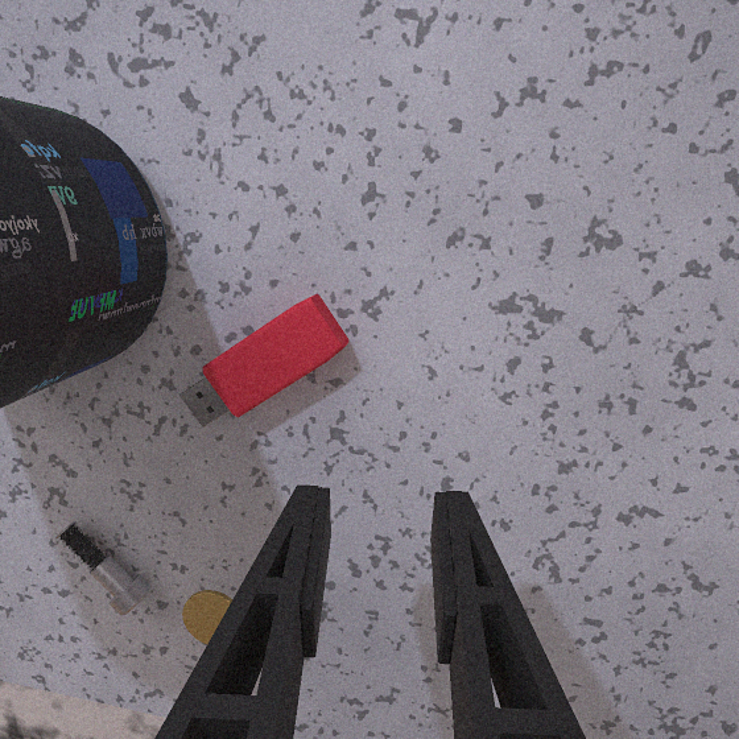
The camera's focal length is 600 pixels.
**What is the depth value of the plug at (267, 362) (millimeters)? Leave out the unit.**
165

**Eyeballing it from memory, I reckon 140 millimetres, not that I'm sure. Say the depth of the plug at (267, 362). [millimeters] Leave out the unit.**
165

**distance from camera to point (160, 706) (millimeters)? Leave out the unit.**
218

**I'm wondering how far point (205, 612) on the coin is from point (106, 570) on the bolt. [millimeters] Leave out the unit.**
35

